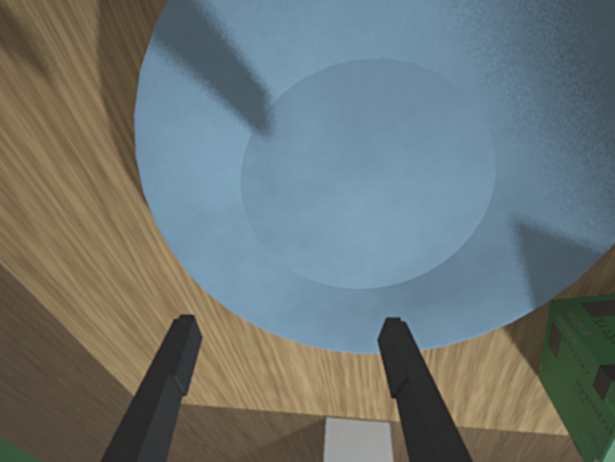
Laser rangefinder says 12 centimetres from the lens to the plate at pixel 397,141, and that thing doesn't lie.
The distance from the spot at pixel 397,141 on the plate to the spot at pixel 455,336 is 11 centimetres.
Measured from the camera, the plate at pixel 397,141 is 12 centimetres away.
